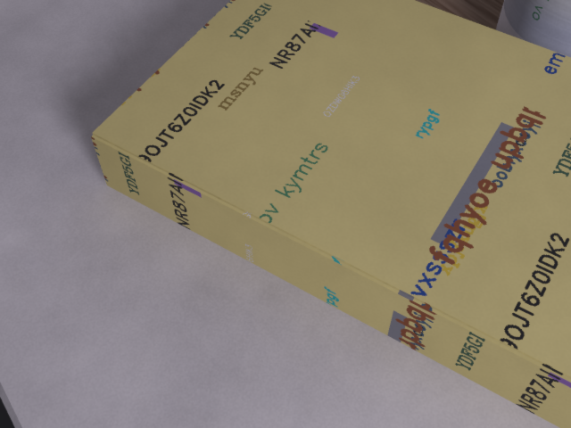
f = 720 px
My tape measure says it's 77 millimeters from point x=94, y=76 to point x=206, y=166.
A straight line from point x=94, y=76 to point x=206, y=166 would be 77 millimeters long.
